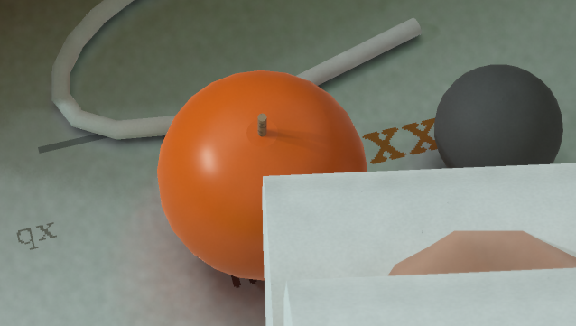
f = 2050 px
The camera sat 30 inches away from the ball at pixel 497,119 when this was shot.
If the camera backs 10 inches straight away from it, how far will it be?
40 inches
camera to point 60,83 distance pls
32 inches
